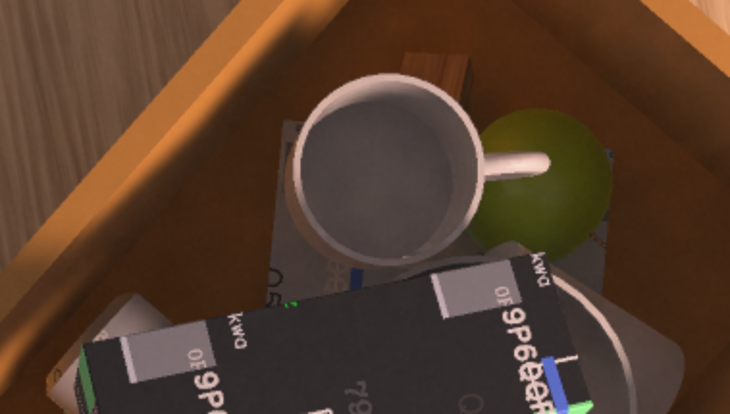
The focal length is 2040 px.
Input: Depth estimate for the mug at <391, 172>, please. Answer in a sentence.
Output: Measured from the camera, the mug at <391, 172> is 1003 mm away.
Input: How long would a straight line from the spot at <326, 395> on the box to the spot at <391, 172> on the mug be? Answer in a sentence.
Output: Measured in 3D, the distance from the spot at <326, 395> on the box to the spot at <391, 172> on the mug is 195 mm.
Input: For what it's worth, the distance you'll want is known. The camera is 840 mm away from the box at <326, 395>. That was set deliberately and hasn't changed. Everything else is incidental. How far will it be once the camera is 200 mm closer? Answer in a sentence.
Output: It works out to 640 mm.
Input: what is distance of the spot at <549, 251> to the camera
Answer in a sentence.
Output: The depth of the spot at <549, 251> is 1008 mm.
